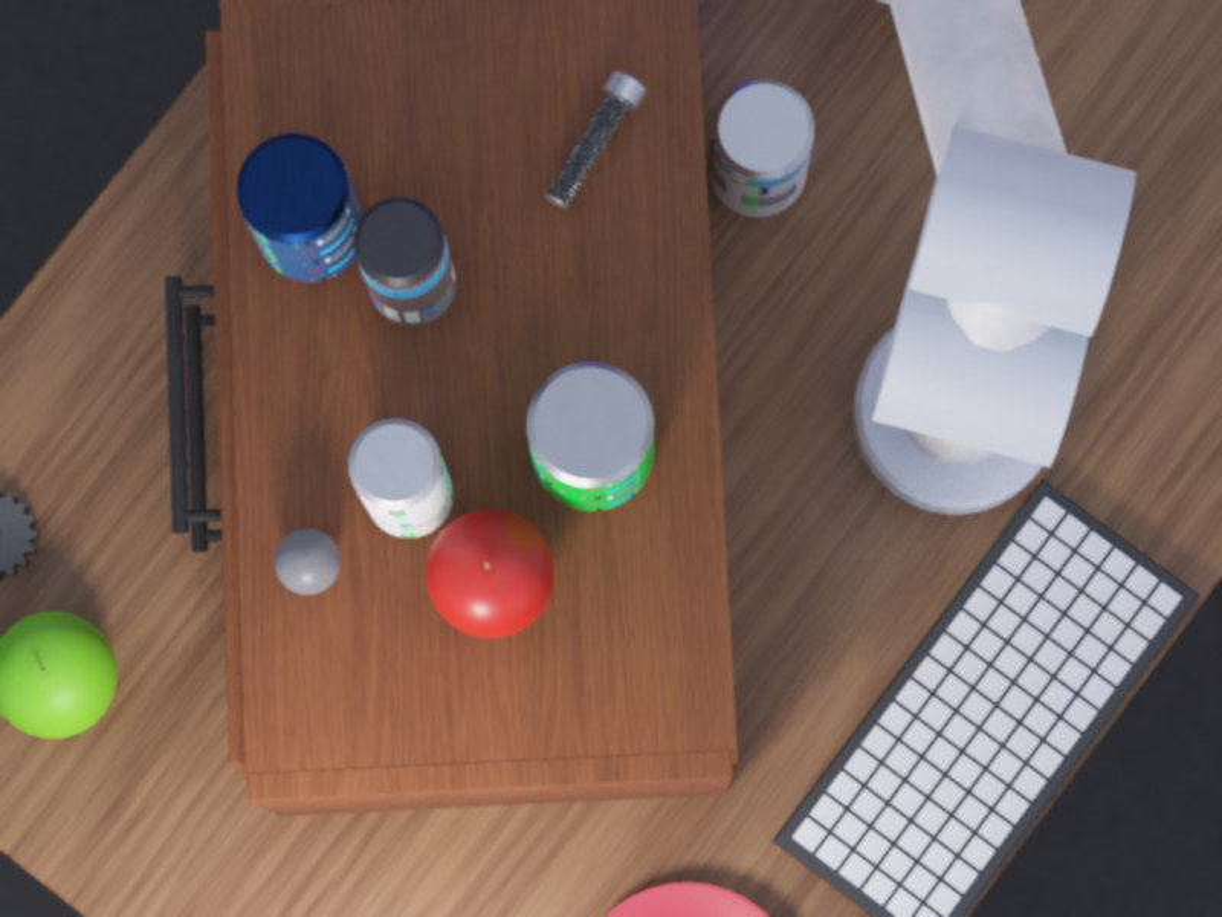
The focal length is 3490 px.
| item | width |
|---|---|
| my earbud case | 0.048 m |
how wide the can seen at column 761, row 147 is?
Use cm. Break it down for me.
Distance from the camera ≈ 225.1 cm
Edge pixels: (711, 144), (810, 152)
Apparent size = √((810 − 711)² + (152 − 144)²) = 99 px
True size = distance from the camera × apparent size / focal length = 225.1 × 99 / 3490 = 6.4 cm
